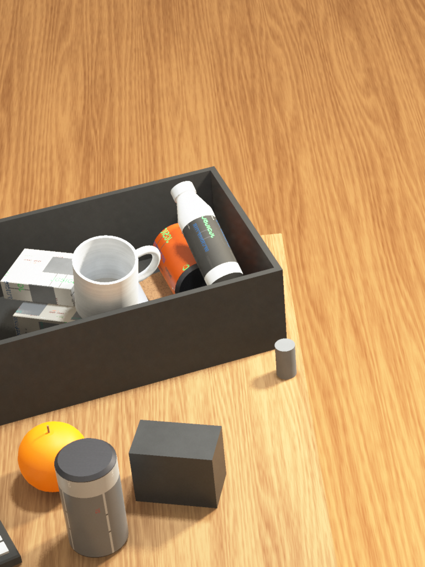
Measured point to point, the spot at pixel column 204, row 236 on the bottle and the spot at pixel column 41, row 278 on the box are 0.21 metres apart.
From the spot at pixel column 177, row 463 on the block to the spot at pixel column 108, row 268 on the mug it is 0.31 metres.
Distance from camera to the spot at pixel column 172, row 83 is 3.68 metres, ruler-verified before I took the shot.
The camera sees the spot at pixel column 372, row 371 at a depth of 2.73 metres.
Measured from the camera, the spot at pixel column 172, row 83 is 3.68 metres away.
